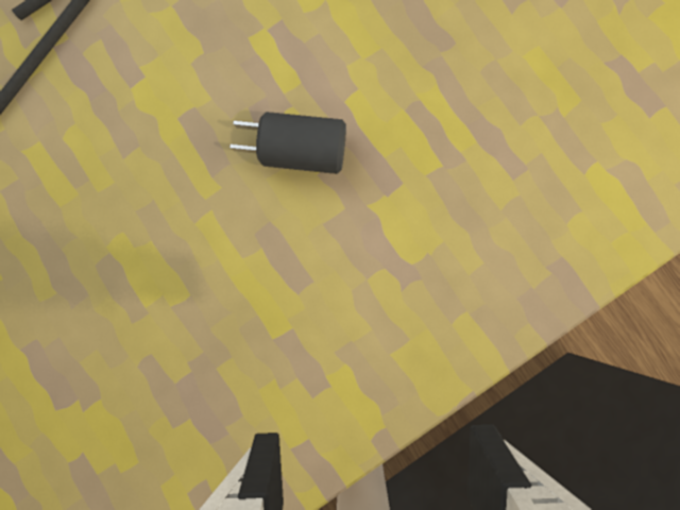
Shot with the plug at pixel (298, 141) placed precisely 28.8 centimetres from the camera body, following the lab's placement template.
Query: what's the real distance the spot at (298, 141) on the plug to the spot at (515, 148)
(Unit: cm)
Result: 16.1 centimetres.
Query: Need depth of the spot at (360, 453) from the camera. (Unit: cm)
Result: 30.2 centimetres.
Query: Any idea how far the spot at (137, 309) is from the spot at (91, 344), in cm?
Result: 4.2 centimetres.
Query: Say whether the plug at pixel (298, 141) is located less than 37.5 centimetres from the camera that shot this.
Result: Yes.
